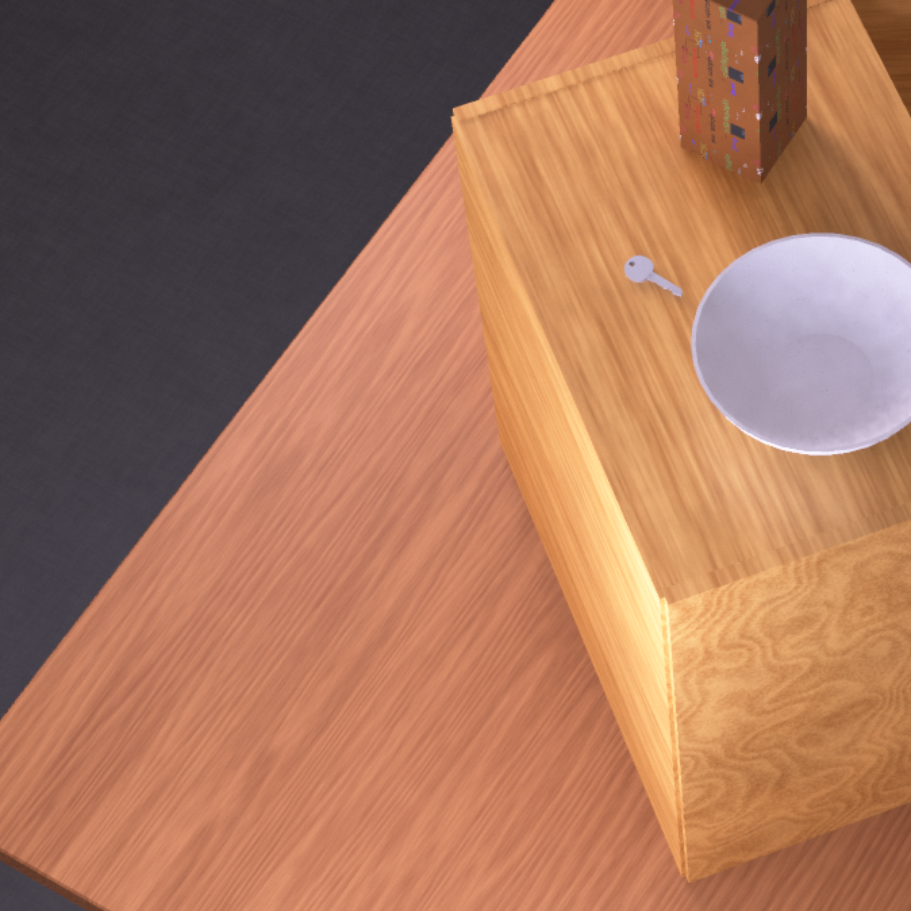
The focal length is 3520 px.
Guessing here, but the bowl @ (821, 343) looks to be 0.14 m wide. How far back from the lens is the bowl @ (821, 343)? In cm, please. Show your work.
Physical size ≈ 16.8 cm
Opposite edges: (736, 258), (904, 426)
Size in the image = √((904 - 736)² + (426 - 258)²) = 238 px
Distance from the camera = focal length × physical size / size in the image = 3520 × 16.8 / 238 = 248.5 cm
